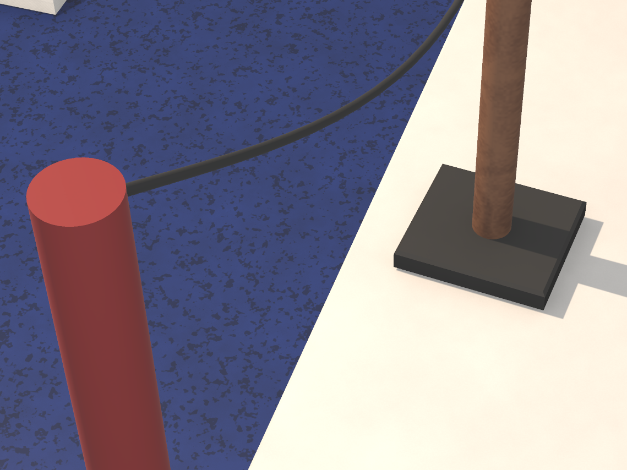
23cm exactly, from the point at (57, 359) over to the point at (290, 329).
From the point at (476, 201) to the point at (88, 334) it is 44cm.
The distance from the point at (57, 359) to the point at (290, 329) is 23cm.
